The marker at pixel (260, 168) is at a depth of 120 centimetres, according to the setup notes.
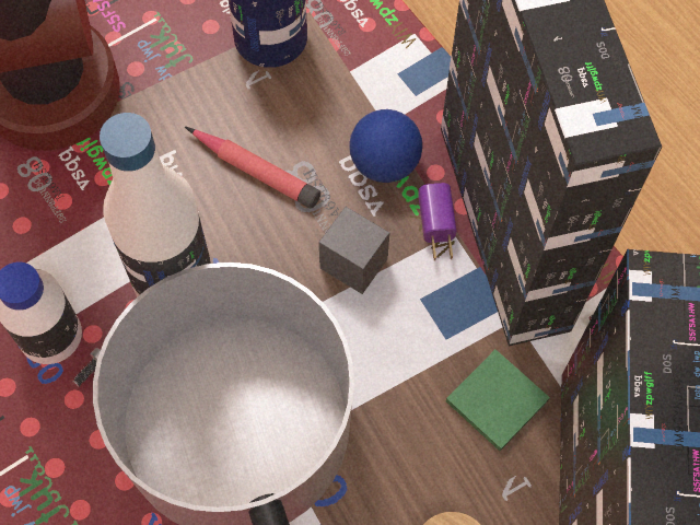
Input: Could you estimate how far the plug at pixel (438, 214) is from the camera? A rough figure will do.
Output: 117 centimetres
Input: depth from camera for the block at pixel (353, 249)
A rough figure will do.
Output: 112 centimetres
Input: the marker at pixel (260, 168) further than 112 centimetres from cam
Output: yes
